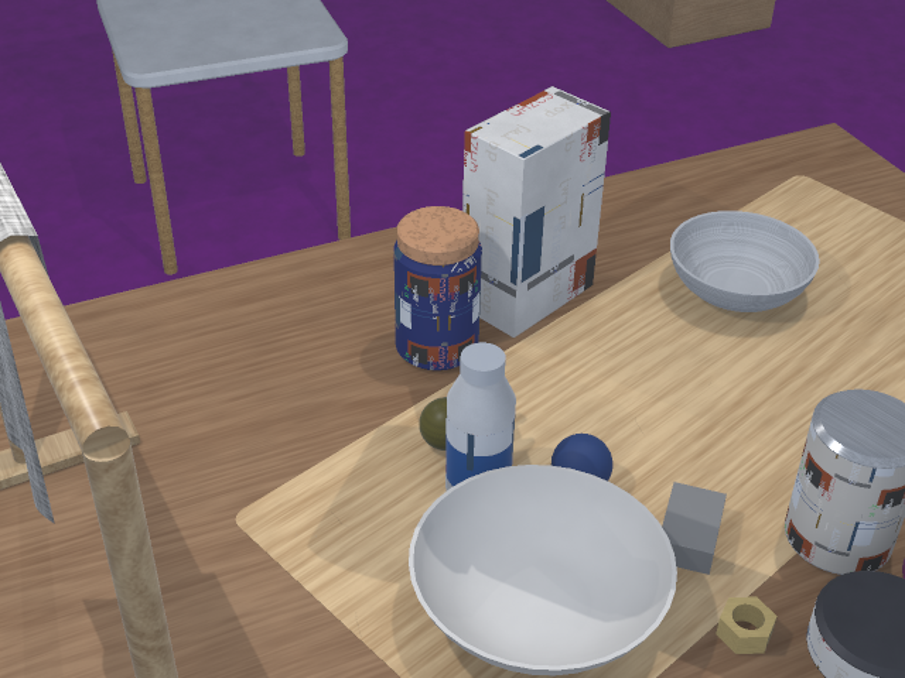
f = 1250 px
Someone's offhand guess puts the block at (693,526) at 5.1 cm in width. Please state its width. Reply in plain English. My estimate is 3.7 cm.
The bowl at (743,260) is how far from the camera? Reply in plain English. Maybe 112.7 cm.
